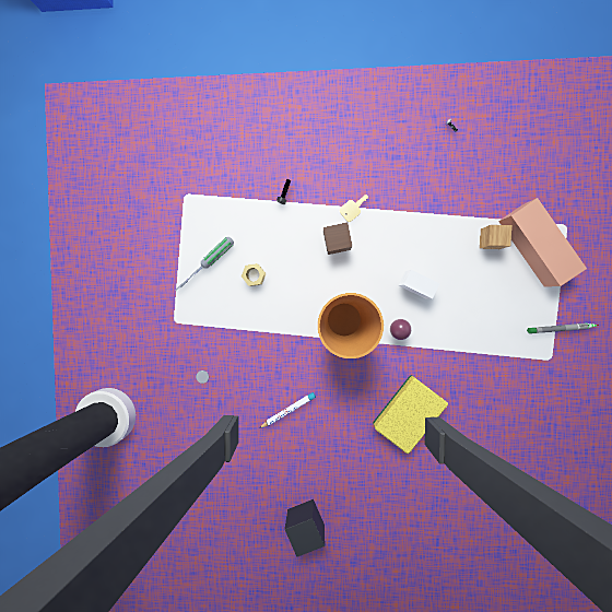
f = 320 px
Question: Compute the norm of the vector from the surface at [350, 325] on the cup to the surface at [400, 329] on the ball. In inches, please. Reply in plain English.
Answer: About 3in.

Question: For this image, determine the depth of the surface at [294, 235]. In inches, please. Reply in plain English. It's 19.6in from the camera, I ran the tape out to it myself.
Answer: Depth: 19.6in.

